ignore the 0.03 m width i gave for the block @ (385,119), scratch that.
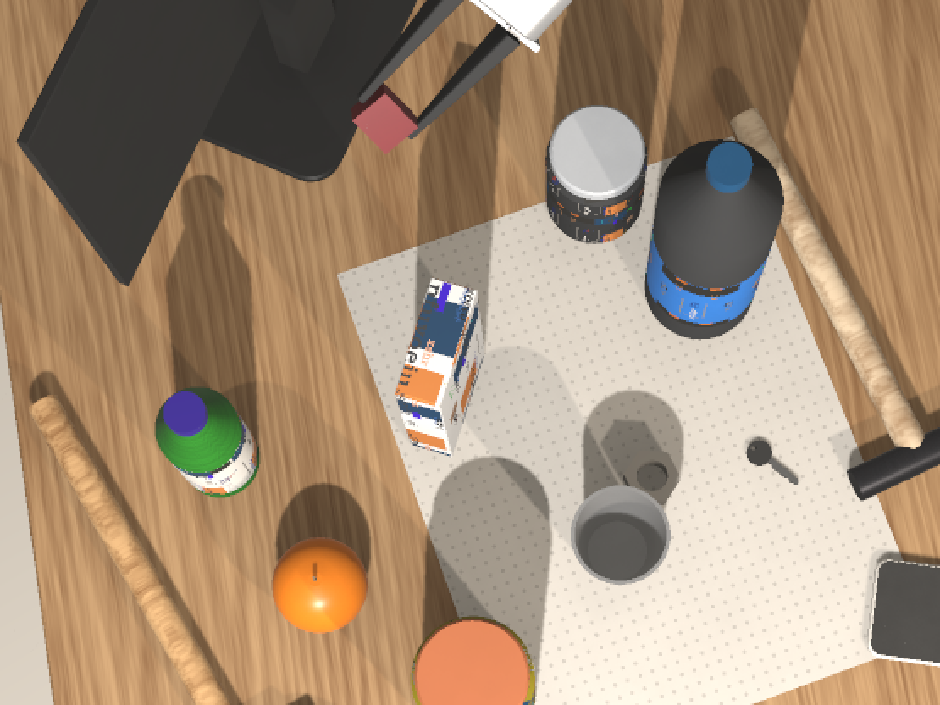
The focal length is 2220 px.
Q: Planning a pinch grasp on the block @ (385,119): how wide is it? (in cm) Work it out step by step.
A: Distance ~ 157.3 cm
Endpoints: (366, 101), (404, 138)
Apparent size = sqrt((404 - 366)**2 + (138 - 101)**2) = 53 px
Actual size = distance * apparent size / focal length = 157.3 * 53 / 2220 = 3.8 cm
